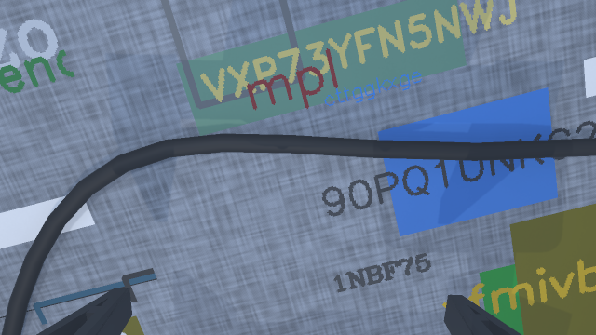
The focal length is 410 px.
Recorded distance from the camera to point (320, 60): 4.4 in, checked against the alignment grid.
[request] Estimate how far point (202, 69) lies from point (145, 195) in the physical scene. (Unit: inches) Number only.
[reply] 1.6
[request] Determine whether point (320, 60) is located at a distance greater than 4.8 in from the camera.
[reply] nope
